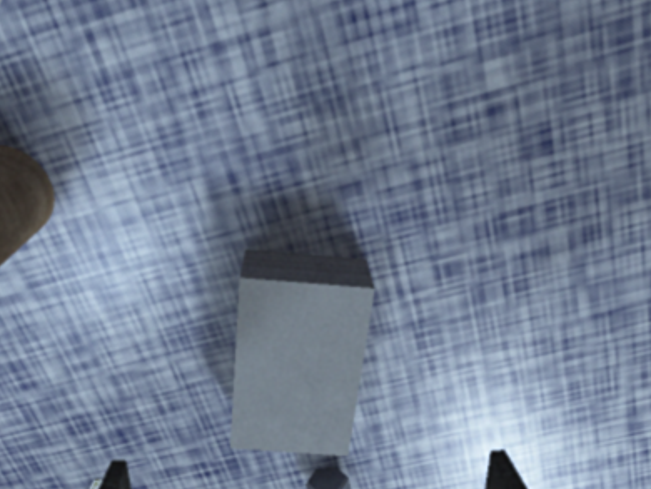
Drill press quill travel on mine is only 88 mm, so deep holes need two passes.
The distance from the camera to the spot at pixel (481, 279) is 220 mm.
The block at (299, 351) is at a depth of 201 mm.
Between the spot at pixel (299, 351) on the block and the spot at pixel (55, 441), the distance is 117 mm.
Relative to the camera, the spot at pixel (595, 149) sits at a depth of 204 mm.
